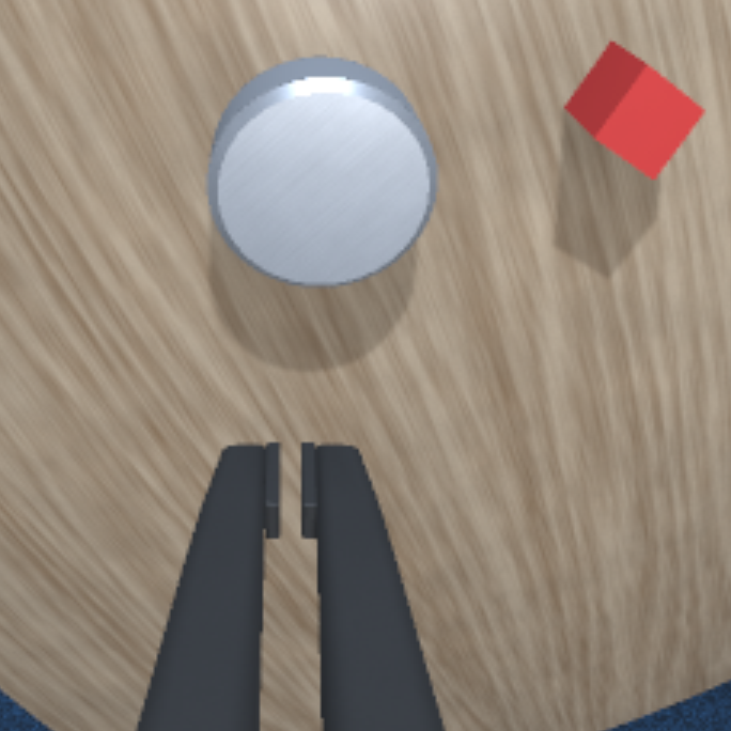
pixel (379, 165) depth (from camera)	279 mm
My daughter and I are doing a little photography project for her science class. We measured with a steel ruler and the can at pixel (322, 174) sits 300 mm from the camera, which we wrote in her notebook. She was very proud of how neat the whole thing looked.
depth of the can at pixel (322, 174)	300 mm
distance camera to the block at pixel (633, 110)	300 mm
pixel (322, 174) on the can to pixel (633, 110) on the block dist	128 mm
